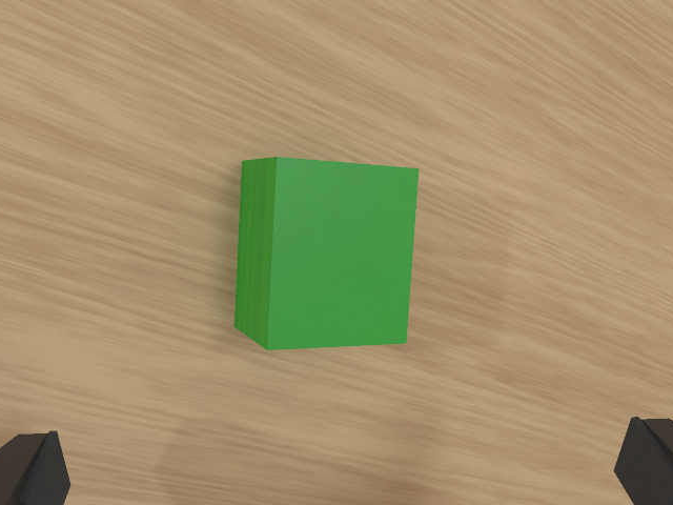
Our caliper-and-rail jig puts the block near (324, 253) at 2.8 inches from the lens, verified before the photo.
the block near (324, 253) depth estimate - 2.8 inches
